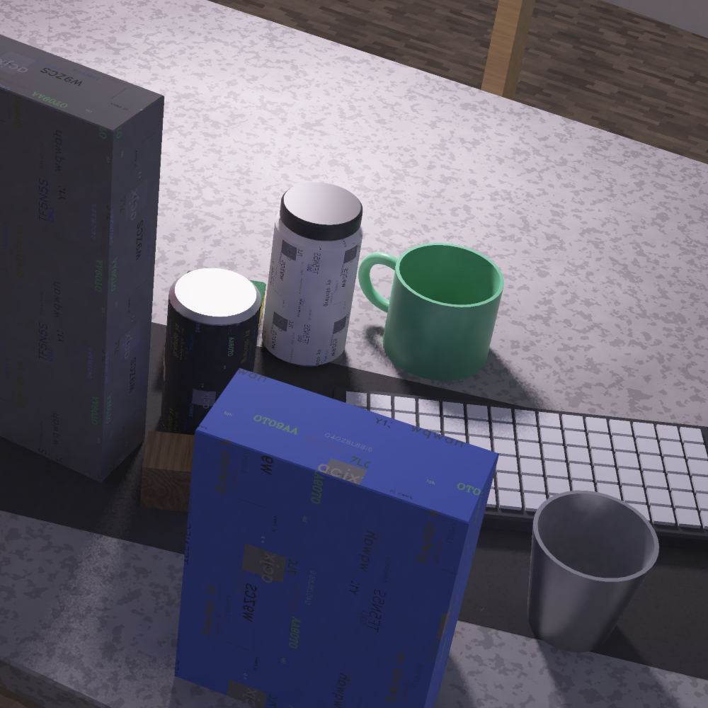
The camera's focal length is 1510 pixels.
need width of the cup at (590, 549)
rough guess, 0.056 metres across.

0.076 metres

